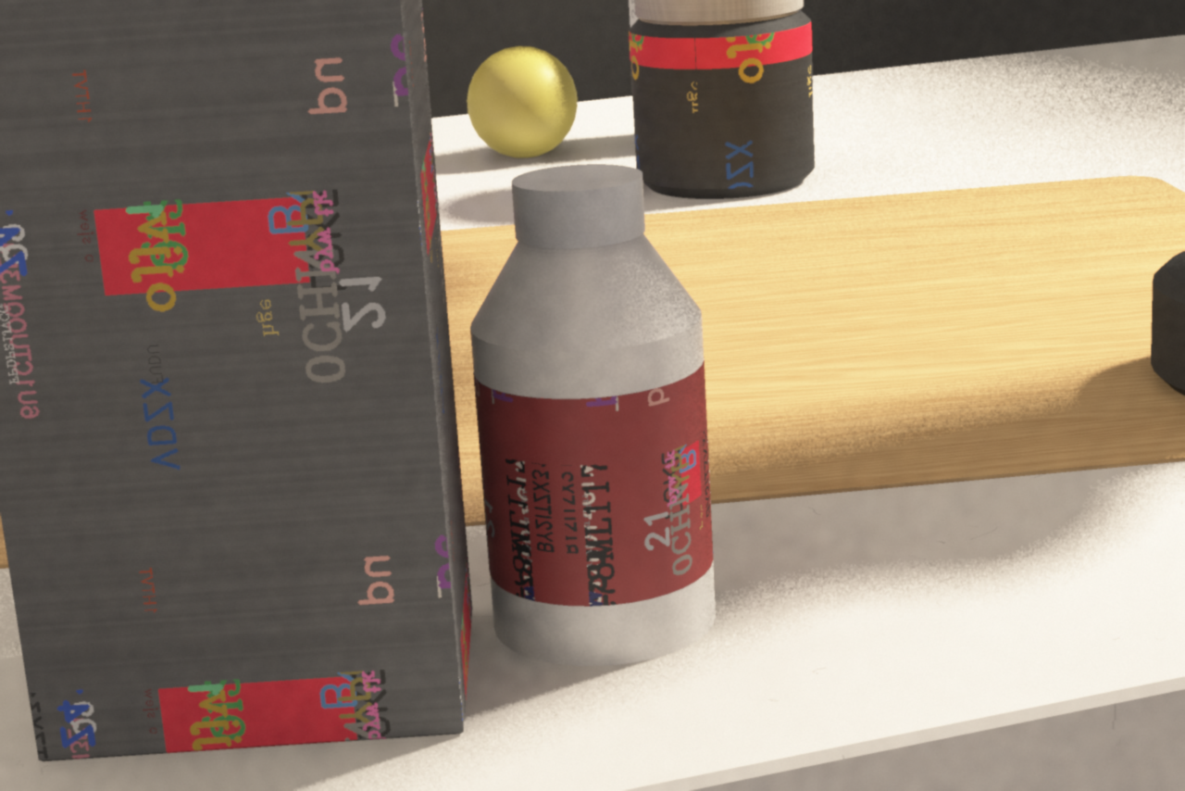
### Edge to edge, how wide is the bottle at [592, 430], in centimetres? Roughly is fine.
Around 5 cm, I'd say.

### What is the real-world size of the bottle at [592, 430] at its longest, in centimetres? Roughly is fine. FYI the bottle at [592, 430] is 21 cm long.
It's 21 cm long.

